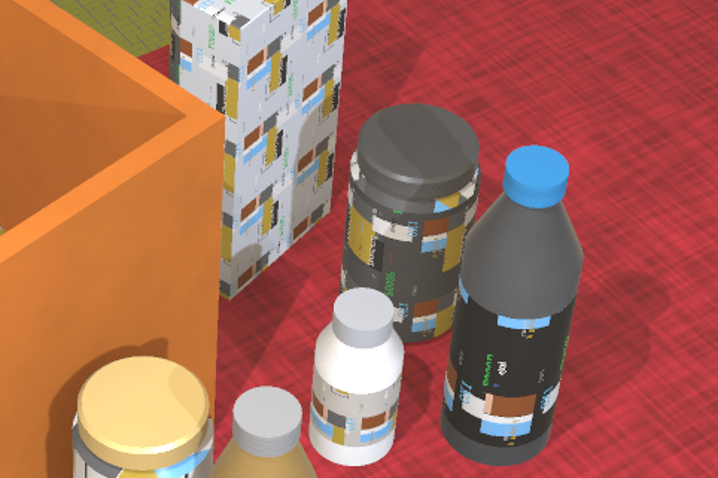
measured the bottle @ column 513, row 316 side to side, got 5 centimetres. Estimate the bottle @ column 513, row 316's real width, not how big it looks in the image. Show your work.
Physical span ≈ 5.0 cm (as stated)
Answer: 5.0 cm
